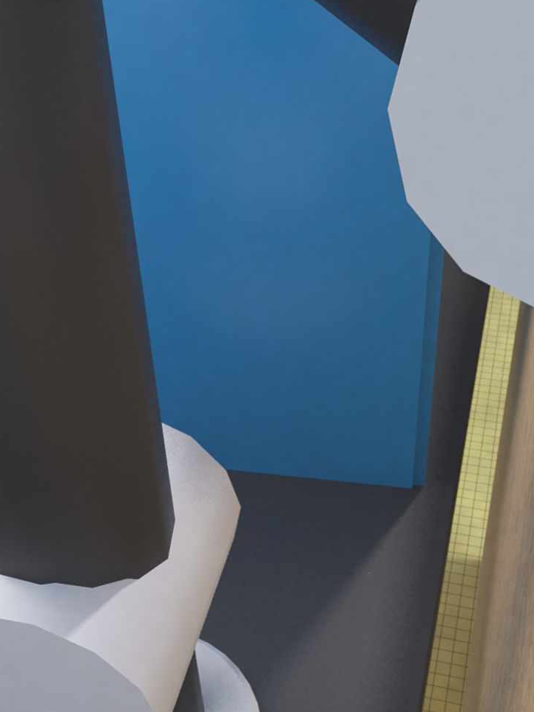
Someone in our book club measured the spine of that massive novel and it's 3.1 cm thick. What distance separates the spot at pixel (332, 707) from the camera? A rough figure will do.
53 cm

